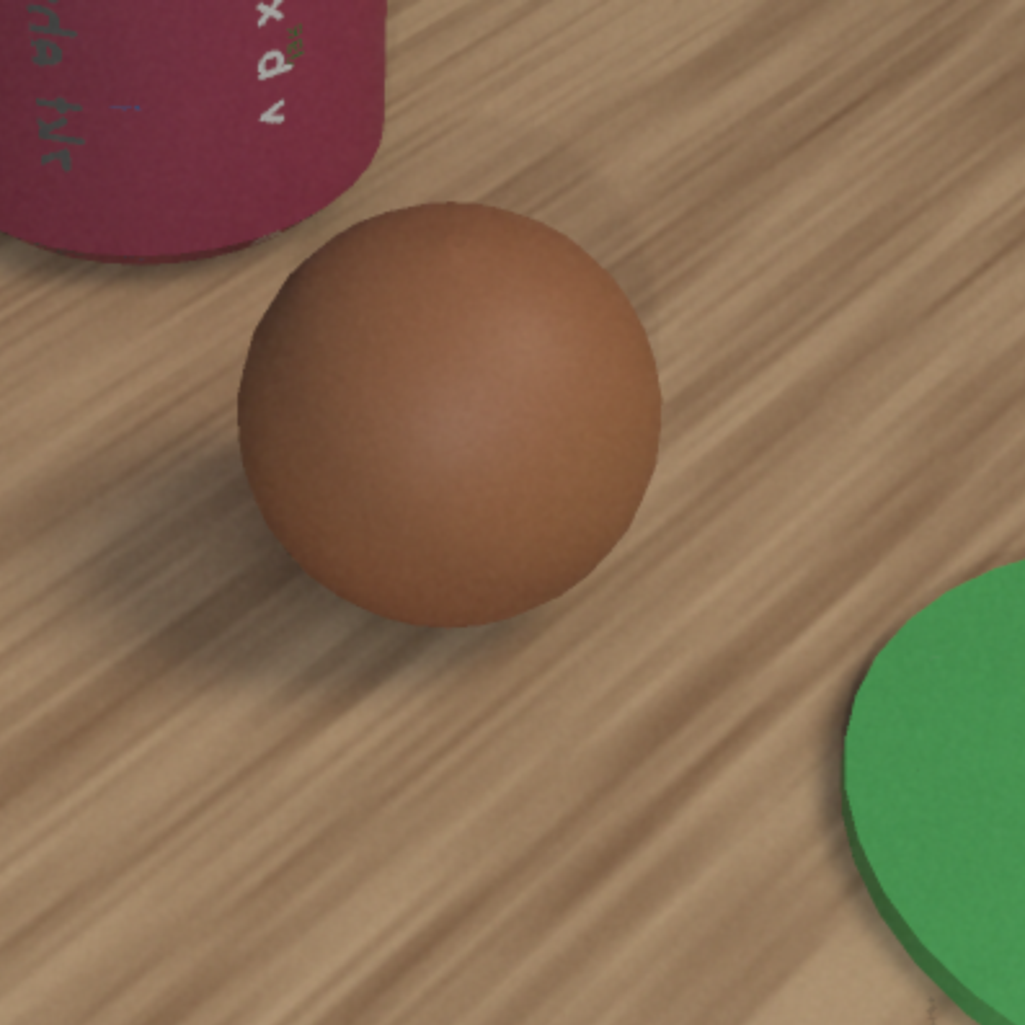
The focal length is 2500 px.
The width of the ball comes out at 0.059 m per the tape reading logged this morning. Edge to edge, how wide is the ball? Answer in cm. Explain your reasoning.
Actual span = 5.9 cm (given)
There's nothing to calculate: the width is 5.9 cm.
